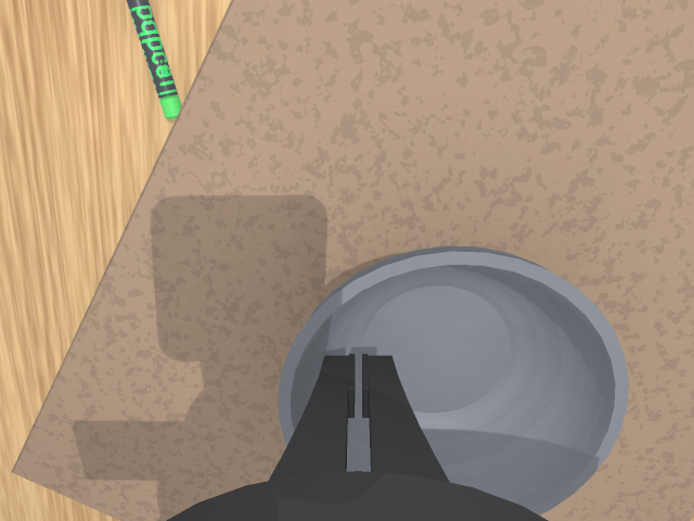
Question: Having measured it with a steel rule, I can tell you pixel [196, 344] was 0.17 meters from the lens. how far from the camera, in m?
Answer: 0.17 meters

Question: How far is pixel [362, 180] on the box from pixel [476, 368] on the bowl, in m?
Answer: 0.072 meters

